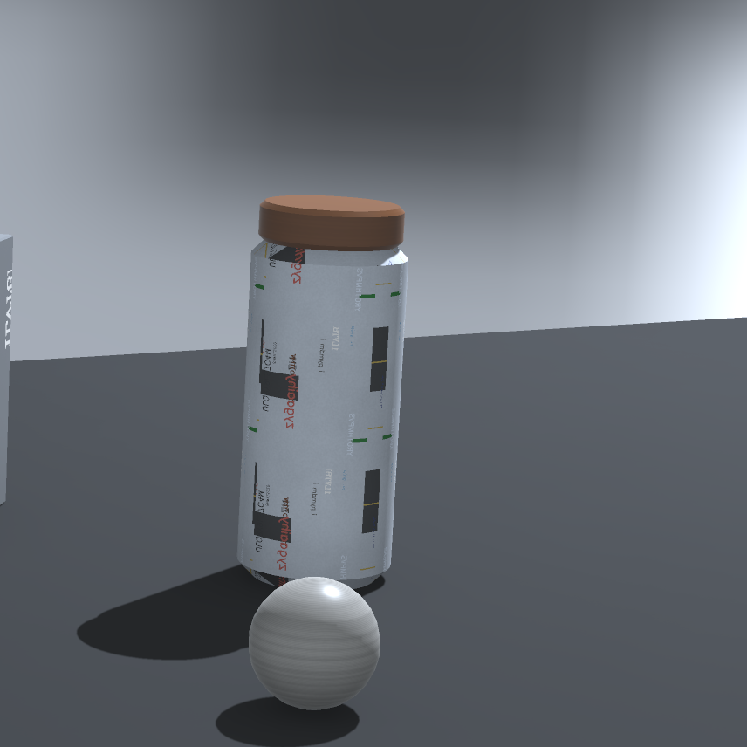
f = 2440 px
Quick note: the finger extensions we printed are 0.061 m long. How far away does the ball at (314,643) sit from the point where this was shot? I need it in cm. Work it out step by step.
Physical size ≈ 4.2 cm
Edge pixels: (267, 596), (361, 690)
Size in the image = √((361 − 267)² + (690 − 596)²) = 133 px
Distance from the camera = focal length × physical size ÷ size in the image = 2440 × 4.2 ÷ 133 = 77.1 cm
